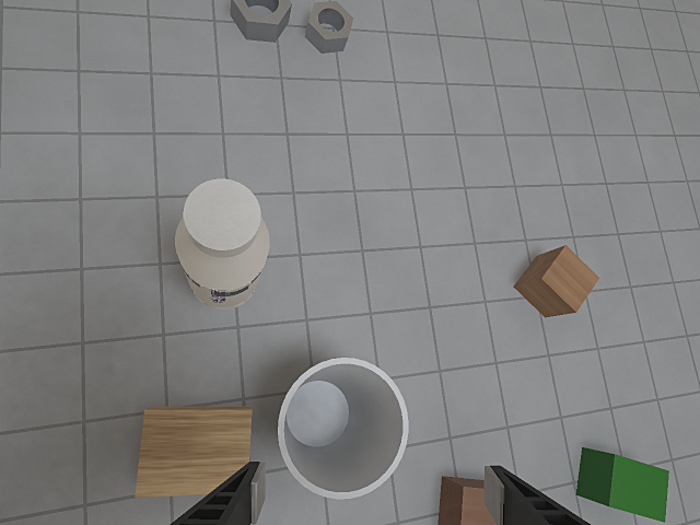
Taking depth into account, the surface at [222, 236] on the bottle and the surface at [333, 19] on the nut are 26.4 cm apart.
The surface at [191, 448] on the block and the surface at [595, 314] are 31.7 cm apart.
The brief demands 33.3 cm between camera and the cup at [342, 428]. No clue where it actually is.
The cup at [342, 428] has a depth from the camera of 31.2 cm.
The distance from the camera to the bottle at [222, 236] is 18.7 cm.
